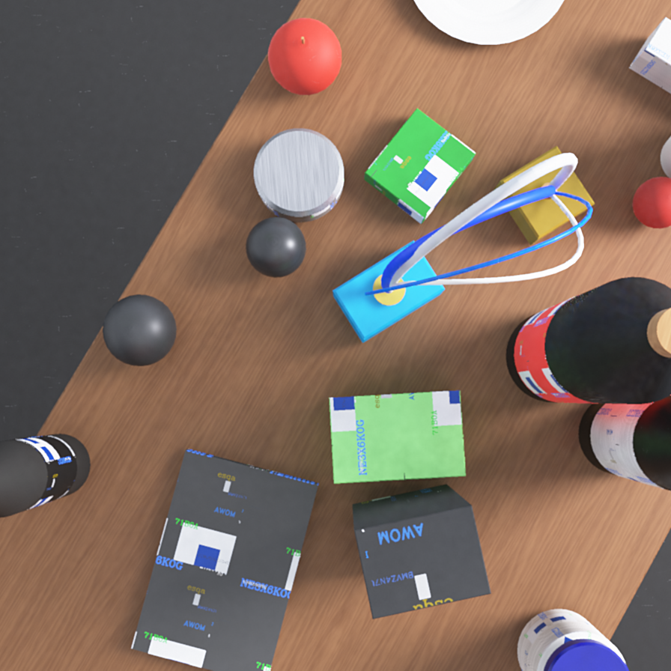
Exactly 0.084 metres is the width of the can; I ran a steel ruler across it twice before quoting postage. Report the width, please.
The span of the can from edge to edge is 0.084 metres.
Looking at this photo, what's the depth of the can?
The range from the camera to the can is 0.781 metres.
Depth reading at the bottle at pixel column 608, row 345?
The bottle at pixel column 608, row 345 sits 0.541 metres from the camera.
